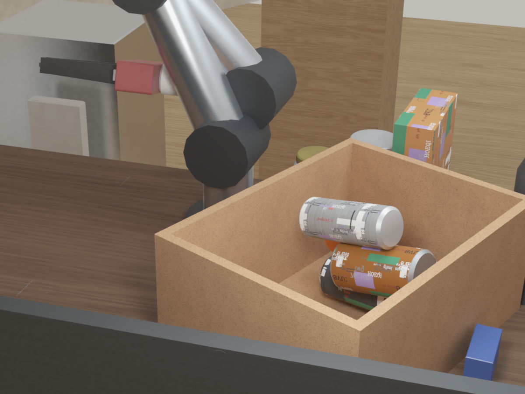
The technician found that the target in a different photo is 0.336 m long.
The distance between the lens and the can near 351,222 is 1.14 m.
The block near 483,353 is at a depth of 1.117 m.
